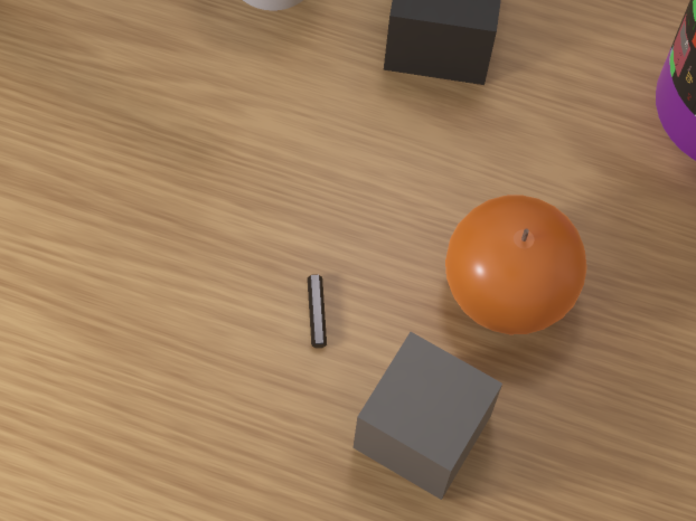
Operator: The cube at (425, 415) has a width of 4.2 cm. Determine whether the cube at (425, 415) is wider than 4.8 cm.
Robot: Nope
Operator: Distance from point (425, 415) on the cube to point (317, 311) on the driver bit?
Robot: 7.7 cm
